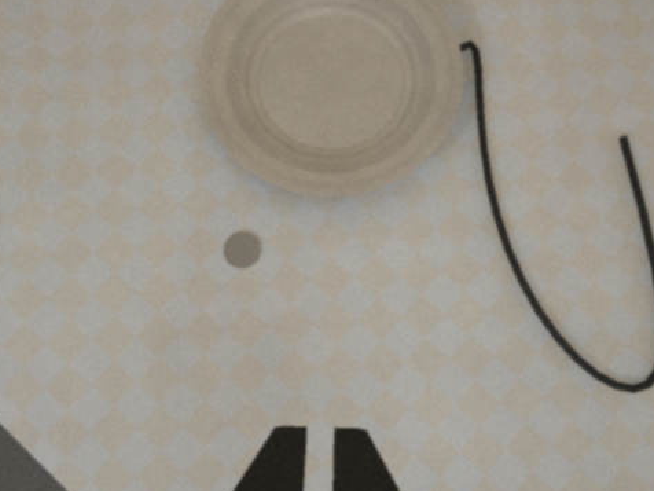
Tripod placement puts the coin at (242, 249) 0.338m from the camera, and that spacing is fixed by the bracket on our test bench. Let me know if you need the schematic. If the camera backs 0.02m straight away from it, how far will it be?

It works out to 0.358m.

